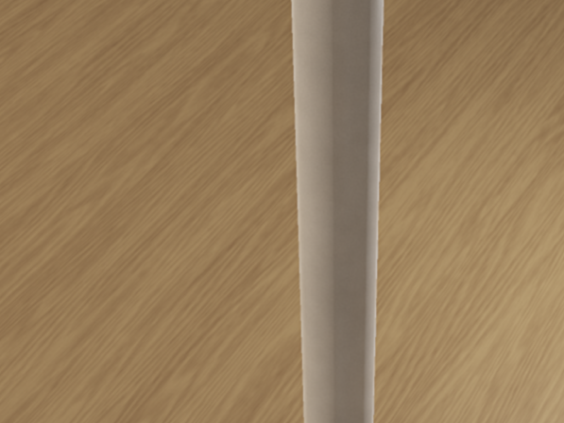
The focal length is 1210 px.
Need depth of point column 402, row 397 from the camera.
It's about 102.1 cm away.

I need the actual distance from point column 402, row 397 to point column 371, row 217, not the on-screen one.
Approximately 44.8 cm.

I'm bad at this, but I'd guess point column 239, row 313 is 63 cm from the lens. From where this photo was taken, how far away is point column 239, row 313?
That's 108.9 cm.

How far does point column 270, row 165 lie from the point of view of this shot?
123.2 cm.

